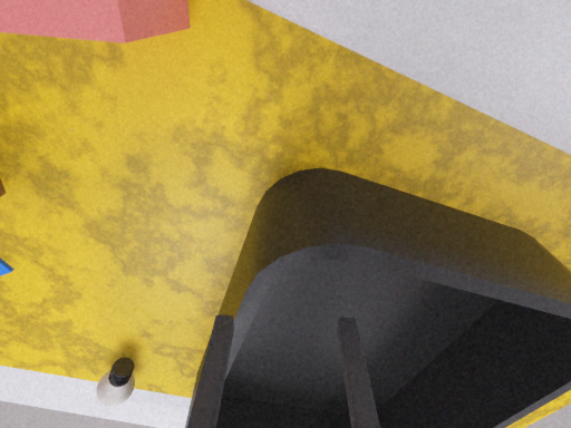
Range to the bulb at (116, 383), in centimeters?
25.1 cm

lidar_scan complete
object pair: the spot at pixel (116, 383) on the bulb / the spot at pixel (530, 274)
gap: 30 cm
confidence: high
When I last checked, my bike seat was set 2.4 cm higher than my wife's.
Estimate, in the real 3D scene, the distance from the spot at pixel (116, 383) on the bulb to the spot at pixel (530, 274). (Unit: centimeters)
30 cm

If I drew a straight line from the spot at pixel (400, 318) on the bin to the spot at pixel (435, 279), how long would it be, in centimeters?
12.9 cm

